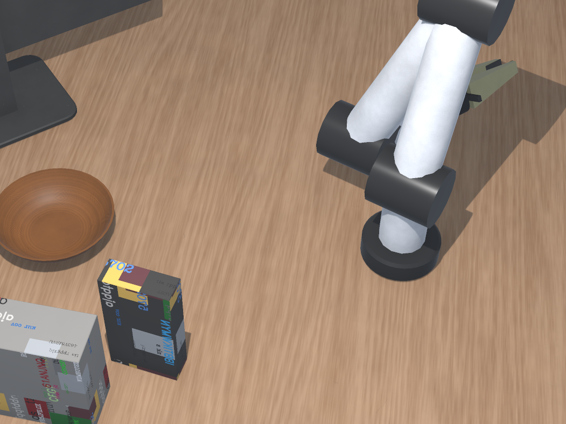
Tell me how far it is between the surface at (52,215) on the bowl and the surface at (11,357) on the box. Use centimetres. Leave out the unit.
36

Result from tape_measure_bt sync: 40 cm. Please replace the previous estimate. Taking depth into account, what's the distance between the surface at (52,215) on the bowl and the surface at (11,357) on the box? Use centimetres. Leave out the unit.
40

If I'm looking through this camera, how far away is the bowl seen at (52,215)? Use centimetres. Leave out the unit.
171

